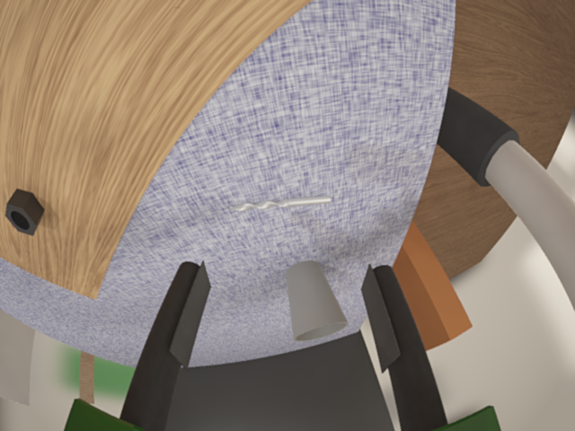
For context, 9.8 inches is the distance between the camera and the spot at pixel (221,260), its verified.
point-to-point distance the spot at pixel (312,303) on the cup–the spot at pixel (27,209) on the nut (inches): 11.8
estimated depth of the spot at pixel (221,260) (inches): 9.8
